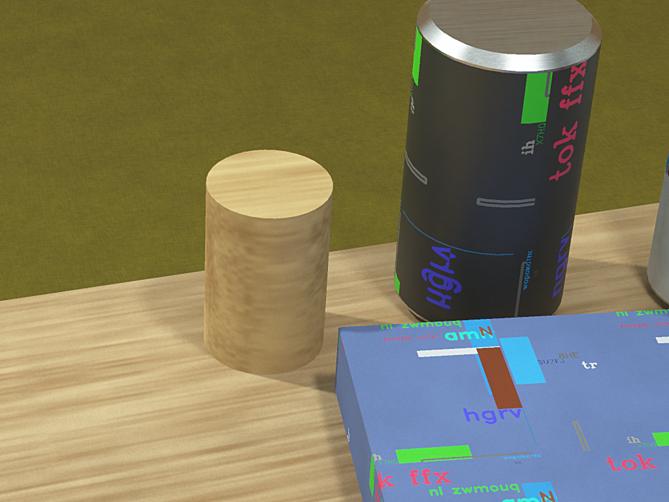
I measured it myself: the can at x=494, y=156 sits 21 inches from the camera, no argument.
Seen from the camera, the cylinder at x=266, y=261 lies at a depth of 20.9 inches.
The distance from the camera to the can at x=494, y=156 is 21 inches.
